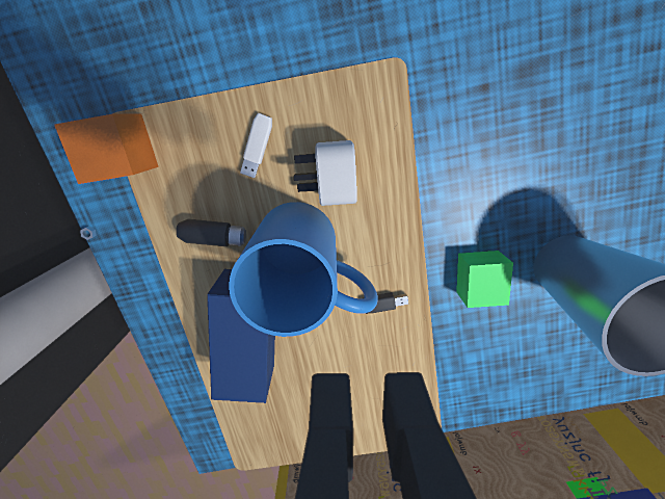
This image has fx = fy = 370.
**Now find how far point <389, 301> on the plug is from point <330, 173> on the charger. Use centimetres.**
13.3 centimetres

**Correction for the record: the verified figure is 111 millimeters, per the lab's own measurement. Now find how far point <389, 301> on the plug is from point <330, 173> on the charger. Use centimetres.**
11.1 centimetres

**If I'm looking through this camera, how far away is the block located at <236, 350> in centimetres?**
24.8 centimetres

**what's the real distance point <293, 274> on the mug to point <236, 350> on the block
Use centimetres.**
6.5 centimetres

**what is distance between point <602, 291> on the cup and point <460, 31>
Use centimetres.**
17 centimetres

